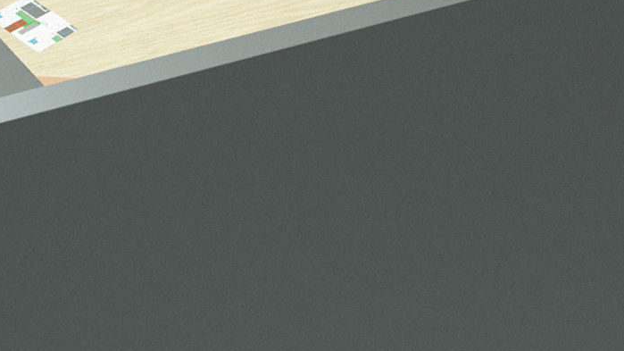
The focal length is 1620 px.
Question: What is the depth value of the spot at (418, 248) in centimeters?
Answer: It's about 103.9 centimetres away.

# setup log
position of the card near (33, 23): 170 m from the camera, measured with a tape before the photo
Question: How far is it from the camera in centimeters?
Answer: Roughly 169.7 centimetres. The 170 m figure must have the wrong number or unit.

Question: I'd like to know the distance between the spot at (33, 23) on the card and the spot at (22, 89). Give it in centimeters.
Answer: 23.6 centimetres

